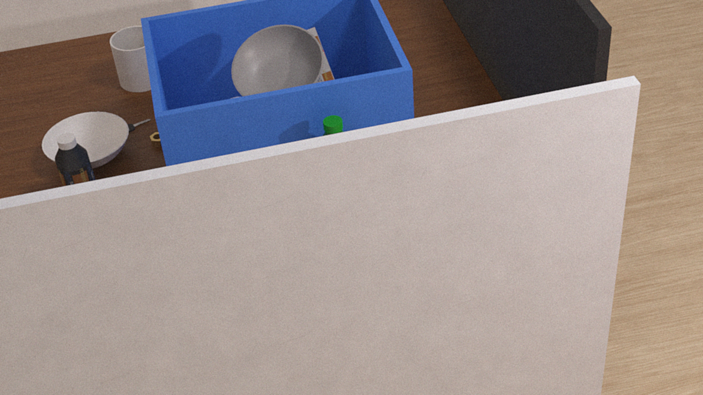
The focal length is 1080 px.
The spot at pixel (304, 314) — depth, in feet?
The distance from the camera to the spot at pixel (304, 314) is 5 feet.
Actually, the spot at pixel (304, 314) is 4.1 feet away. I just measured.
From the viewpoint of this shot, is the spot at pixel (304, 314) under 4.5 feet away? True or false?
true
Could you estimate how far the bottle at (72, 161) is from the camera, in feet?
The distance between the lens and the bottle at (72, 161) is 4.8 feet.
